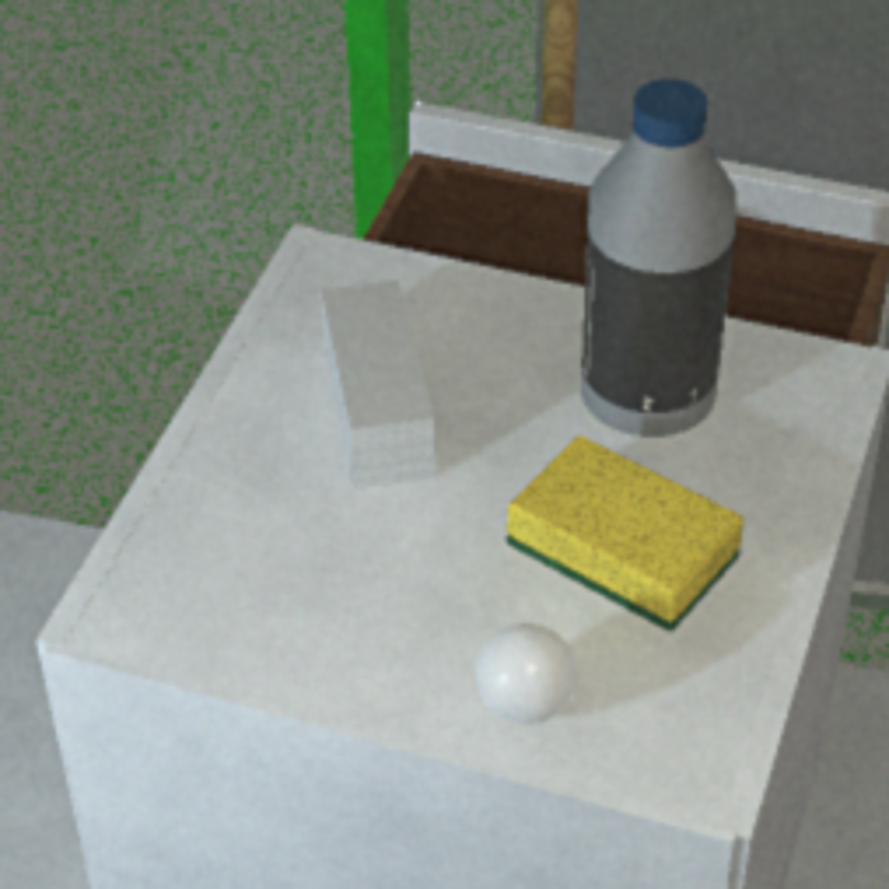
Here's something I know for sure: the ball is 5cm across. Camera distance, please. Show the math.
True size = 5.0 cm (given)
Edge pixels: (477, 673), (575, 673)
Apparent size = 575 - 477 = 98 px
Focal length ≈ 2170 px
Distance from the camera = focal length × true size / apparent size = 2170 × 5.0 / 98 = 110.7 cm
